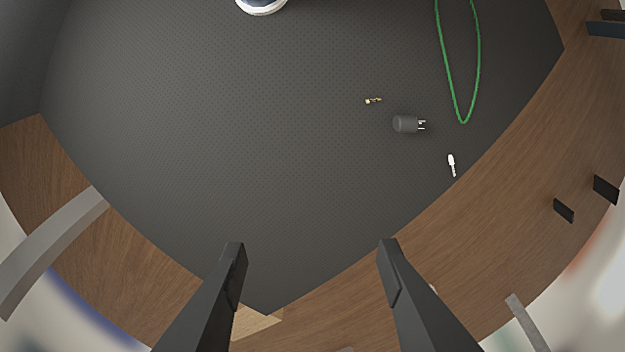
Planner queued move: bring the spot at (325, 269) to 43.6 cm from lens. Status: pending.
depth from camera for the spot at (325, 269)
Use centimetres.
51.4 cm.
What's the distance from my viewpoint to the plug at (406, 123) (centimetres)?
33.9 cm.
